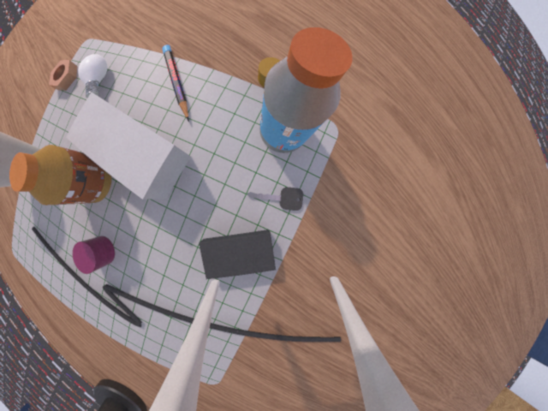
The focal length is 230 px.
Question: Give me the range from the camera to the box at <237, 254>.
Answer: 20.7 centimeters

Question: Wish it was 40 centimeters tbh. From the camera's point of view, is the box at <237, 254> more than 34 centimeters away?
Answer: no

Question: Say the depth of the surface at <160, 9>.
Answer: 20.9 centimeters

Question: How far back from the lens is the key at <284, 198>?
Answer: 22.9 centimeters

